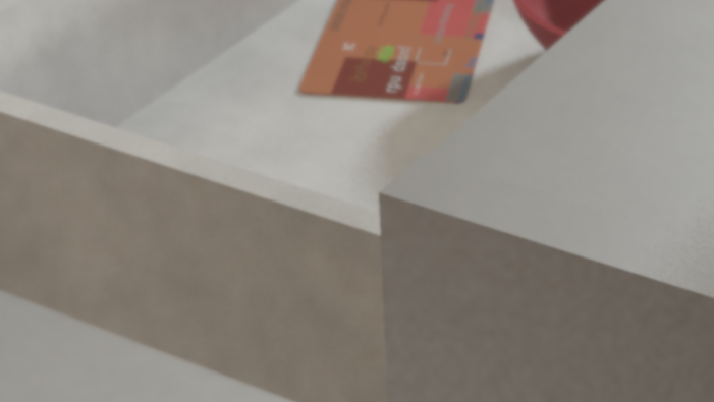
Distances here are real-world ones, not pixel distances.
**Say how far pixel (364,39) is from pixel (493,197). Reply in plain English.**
~0.254 meters

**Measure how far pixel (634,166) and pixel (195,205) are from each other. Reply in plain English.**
About 0.118 meters apart.

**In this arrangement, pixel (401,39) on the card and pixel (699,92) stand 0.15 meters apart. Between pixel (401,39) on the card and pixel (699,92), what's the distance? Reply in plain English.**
0.15 meters, going by the figure you gave.

